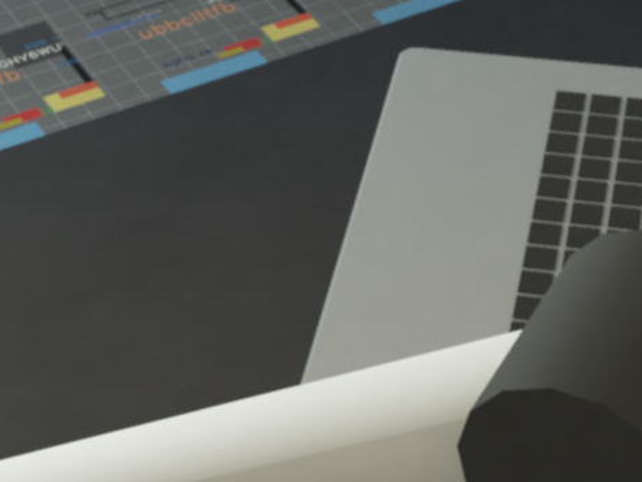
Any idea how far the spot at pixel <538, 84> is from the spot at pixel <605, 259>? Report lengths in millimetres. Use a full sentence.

The 3D distance between the spot at pixel <538, 84> and the spot at pixel <605, 259> comes to 541 mm.

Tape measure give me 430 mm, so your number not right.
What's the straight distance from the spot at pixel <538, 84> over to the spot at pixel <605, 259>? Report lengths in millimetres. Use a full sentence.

The direct distance between the spot at pixel <538, 84> and the spot at pixel <605, 259> works out to 430 mm.

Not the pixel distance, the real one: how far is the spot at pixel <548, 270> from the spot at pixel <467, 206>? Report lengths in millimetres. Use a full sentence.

A straight line from the spot at pixel <548, 270> to the spot at pixel <467, 206> would be 50 mm long.

